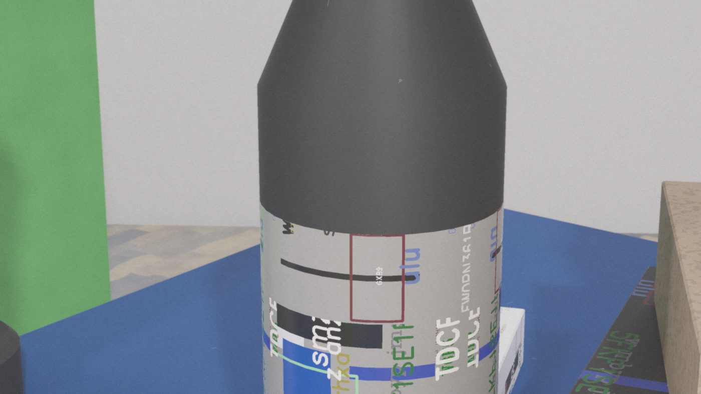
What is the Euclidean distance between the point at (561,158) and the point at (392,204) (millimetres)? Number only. 2667
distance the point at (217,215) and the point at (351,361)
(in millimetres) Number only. 2715
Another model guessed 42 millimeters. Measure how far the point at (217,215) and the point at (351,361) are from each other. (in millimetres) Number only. 2715
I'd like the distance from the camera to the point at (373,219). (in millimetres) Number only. 397
